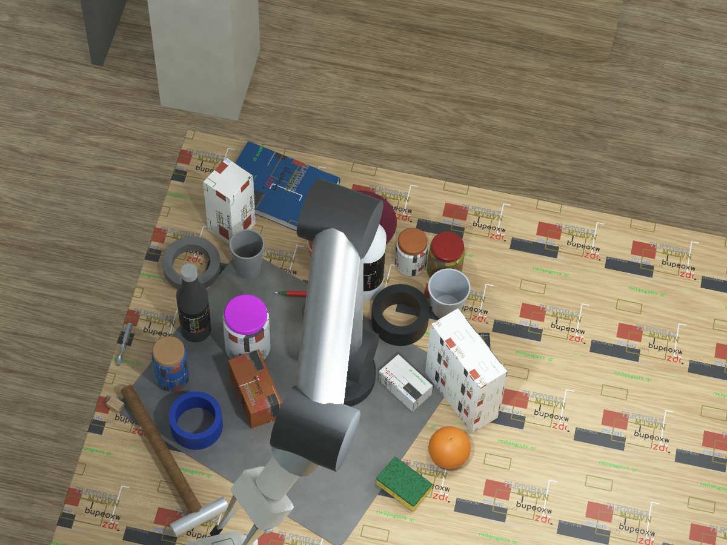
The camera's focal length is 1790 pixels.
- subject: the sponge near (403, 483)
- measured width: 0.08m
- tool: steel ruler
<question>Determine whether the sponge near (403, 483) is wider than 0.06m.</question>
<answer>Yes</answer>
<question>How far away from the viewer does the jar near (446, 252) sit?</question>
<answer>4.39m</answer>
